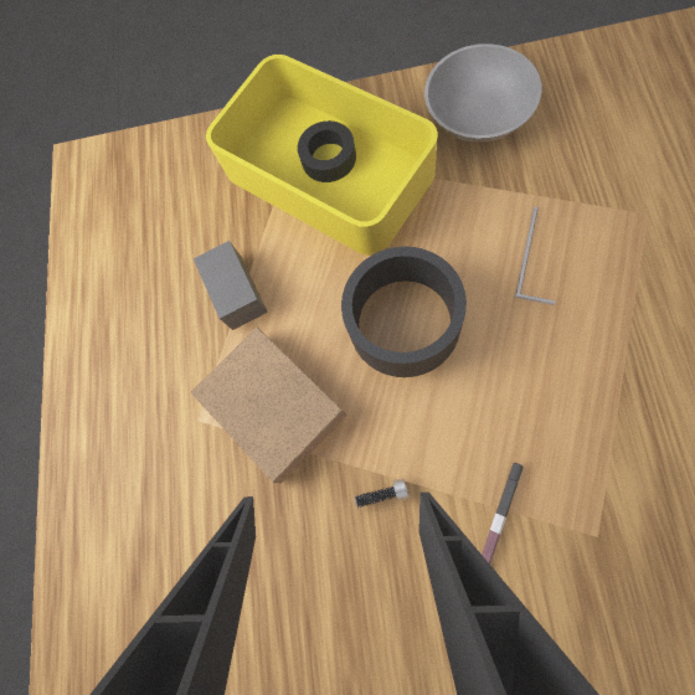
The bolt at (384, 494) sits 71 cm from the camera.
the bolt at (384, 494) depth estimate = 71 cm
